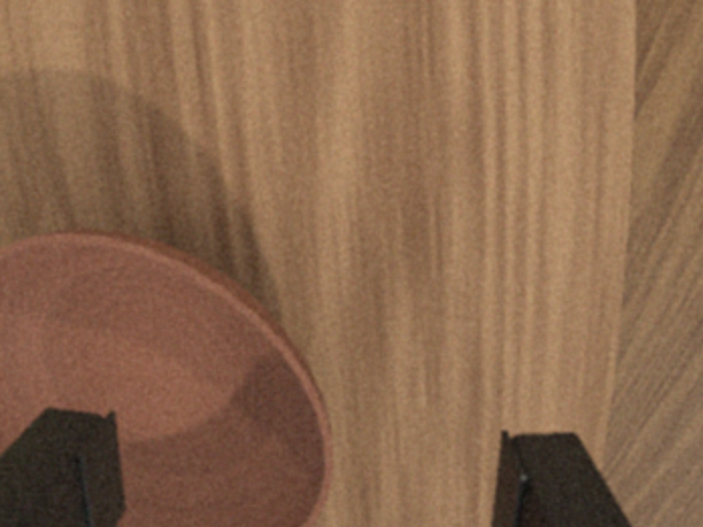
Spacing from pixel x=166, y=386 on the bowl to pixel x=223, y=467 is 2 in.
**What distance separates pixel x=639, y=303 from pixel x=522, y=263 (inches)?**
2.3 in

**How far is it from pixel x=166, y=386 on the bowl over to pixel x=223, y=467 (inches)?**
It's 2 in.

